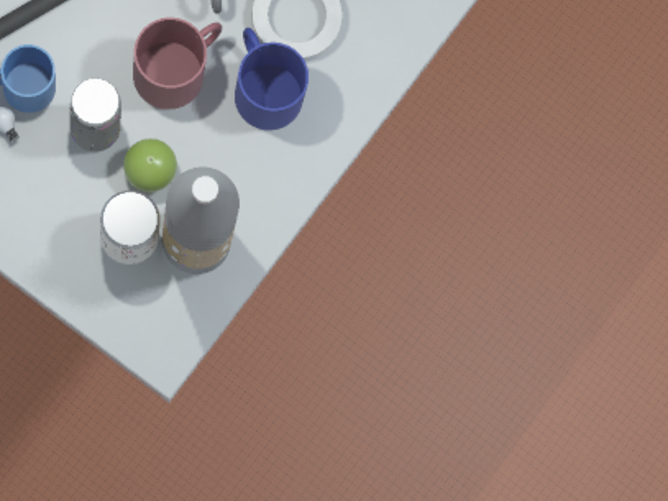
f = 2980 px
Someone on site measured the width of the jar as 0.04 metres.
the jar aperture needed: 0.04 metres
